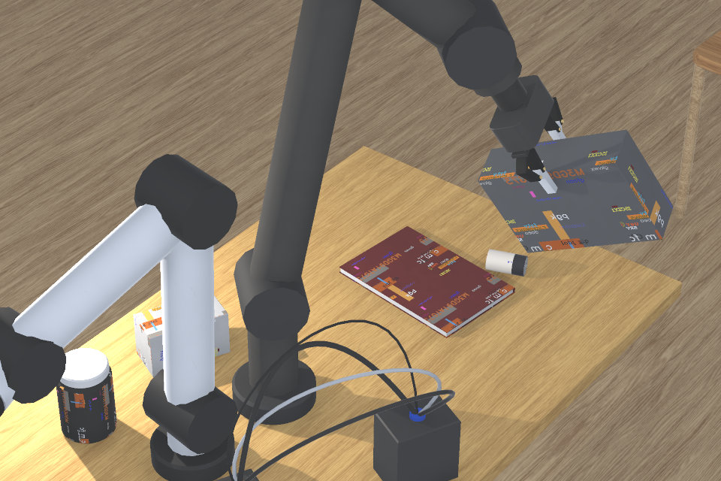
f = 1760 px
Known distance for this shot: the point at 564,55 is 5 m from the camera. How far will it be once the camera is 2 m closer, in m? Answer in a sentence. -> It works out to 3 m.
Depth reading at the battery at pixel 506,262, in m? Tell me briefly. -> 2.77 m.
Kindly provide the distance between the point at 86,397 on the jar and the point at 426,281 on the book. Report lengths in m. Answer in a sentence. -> I get 0.61 m.
